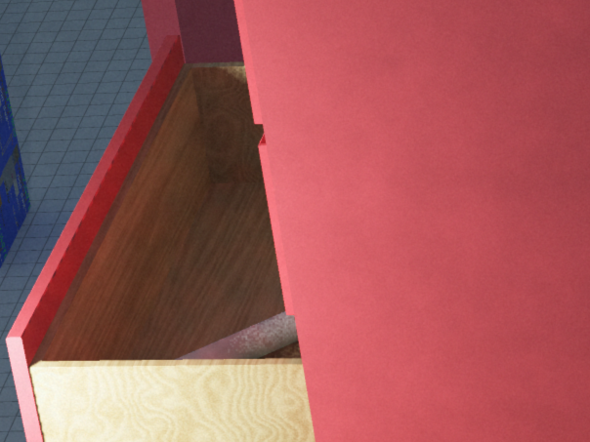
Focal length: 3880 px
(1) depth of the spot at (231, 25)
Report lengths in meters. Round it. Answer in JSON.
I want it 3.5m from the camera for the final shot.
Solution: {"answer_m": 4.6}
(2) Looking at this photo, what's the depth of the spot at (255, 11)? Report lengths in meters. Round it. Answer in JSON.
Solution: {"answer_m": 2.6}
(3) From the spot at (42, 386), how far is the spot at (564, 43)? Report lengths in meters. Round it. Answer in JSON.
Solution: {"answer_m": 0.5}
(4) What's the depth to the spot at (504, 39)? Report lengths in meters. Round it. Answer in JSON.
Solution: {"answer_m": 2.6}
